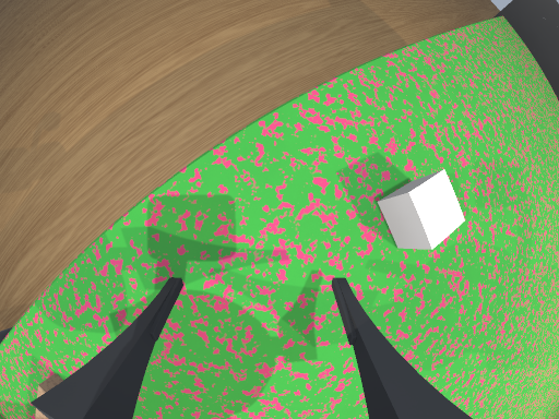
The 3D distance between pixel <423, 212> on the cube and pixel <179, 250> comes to 0.13 m.
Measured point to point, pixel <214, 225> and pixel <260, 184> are 0.03 m apart.
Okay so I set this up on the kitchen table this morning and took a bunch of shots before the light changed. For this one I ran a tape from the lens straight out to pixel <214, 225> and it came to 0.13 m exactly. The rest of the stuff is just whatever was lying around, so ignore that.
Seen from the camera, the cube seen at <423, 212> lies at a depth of 0.11 m.
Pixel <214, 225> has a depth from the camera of 0.13 m.
